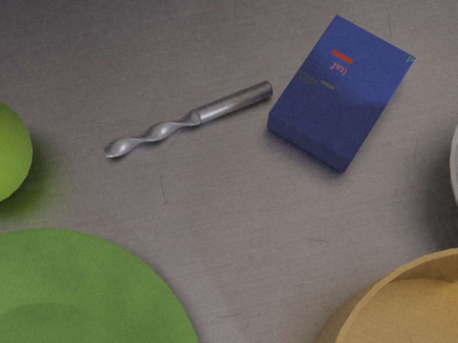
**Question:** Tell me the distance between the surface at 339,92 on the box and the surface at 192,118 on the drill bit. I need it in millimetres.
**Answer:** approximately 106 millimetres

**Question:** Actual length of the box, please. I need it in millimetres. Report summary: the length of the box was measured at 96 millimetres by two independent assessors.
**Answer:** 96 millimetres

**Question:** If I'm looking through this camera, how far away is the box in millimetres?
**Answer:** approximately 384 millimetres

